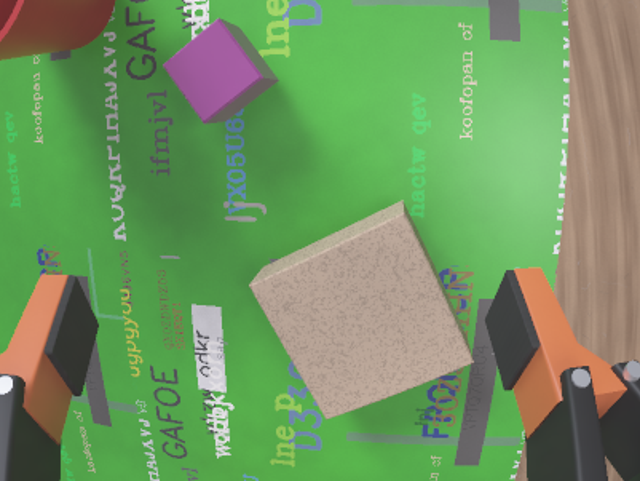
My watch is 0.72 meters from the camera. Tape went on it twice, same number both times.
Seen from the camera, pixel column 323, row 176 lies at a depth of 0.23 meters.
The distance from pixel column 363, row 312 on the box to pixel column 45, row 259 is 0.179 meters.
